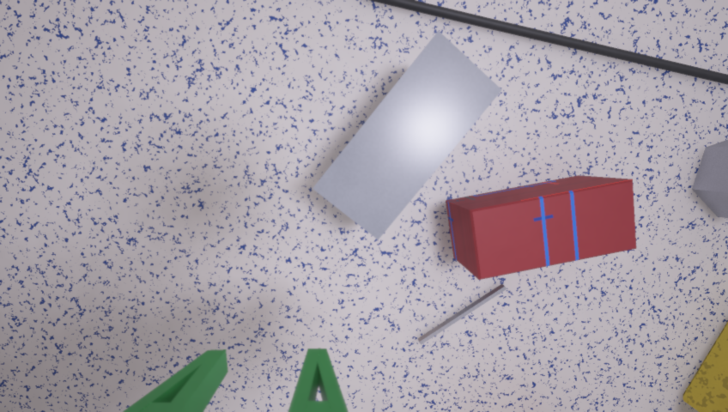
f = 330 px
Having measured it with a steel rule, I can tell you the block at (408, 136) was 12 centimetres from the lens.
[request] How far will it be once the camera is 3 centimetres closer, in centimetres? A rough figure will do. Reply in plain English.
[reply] That would be 9 centimetres.
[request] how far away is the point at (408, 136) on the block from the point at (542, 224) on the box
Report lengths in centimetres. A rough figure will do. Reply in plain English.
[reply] 7 centimetres
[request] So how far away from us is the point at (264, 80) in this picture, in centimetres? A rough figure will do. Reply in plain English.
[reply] 16 centimetres from the camera.
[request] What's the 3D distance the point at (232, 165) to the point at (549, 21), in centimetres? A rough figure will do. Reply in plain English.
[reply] Straight line: 17 centimetres.
